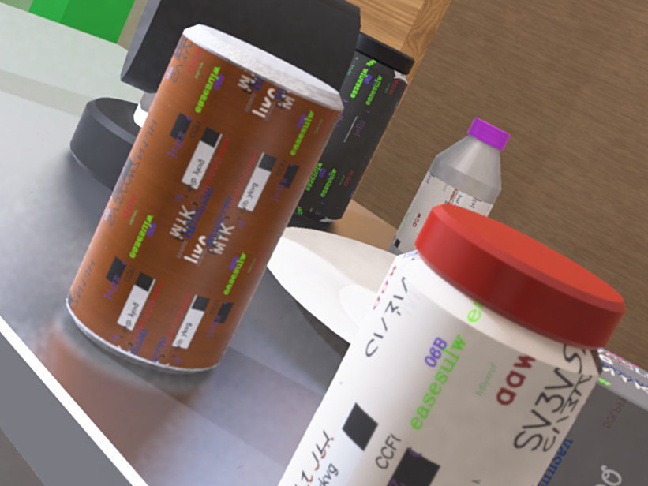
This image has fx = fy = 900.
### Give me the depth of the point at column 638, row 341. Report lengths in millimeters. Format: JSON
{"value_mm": 3565}

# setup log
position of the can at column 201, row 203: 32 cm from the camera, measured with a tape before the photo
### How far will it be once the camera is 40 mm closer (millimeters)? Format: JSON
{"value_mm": 280}

